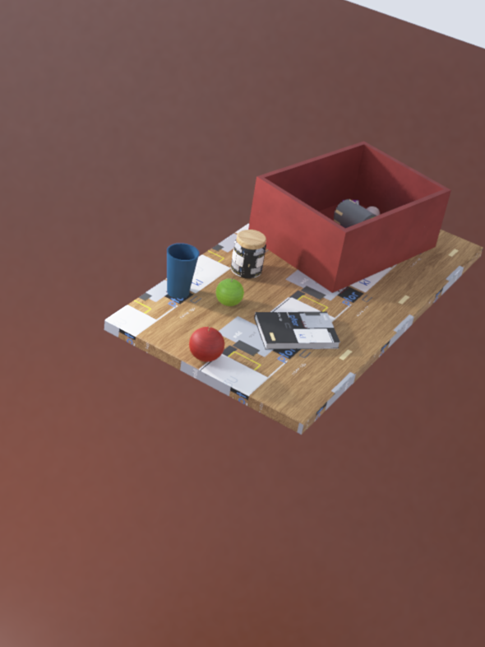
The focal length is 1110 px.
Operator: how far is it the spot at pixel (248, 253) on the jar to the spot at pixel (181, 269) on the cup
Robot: roughly 19 cm
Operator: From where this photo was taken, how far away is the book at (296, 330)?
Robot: roughly 247 cm
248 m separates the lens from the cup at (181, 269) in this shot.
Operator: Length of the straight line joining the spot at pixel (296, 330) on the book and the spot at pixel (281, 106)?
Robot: roughly 327 cm
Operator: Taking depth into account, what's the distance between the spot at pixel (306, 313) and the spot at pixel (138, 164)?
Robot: roughly 249 cm
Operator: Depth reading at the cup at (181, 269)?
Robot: 248 m can't be right. It looks like about 248 cm.
